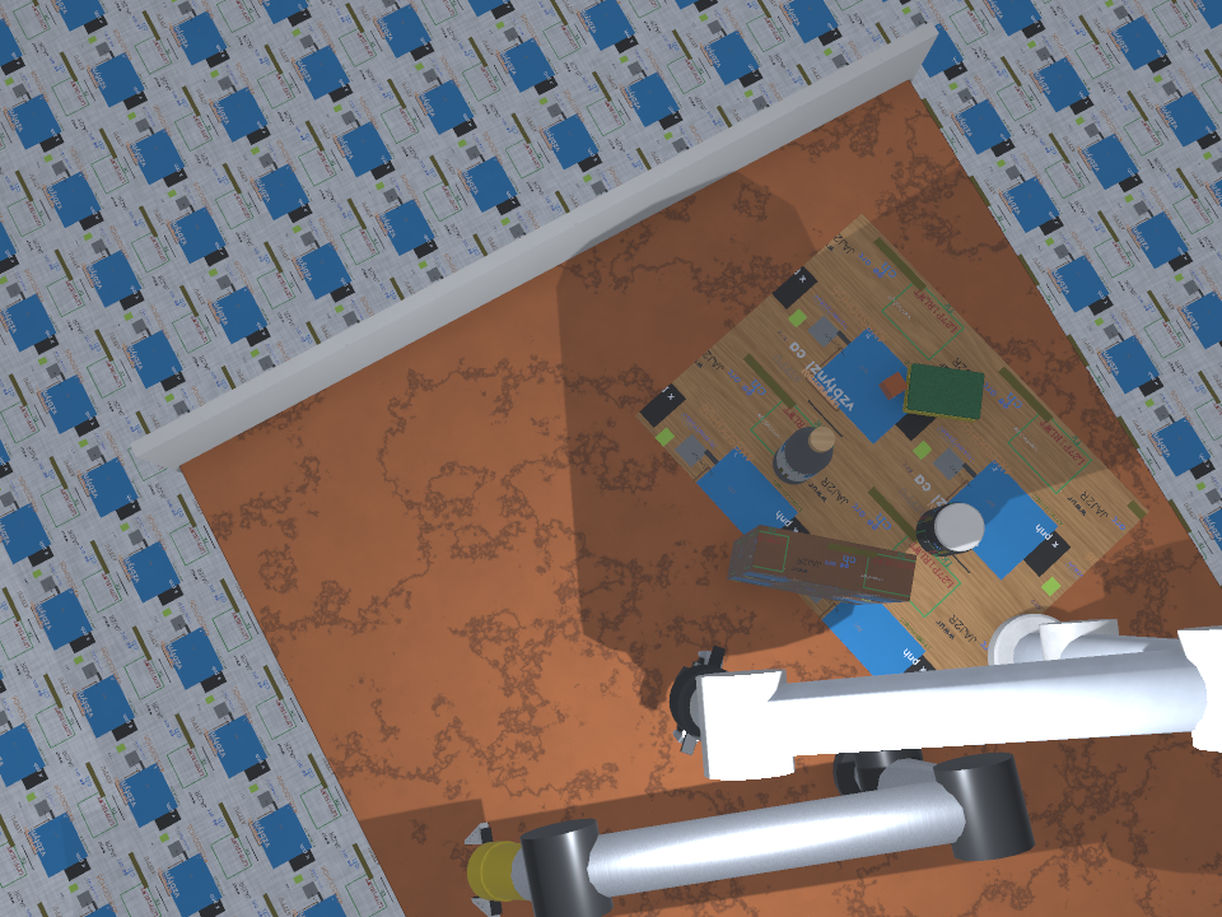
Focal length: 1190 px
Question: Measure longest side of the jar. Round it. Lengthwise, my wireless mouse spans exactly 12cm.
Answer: 9cm

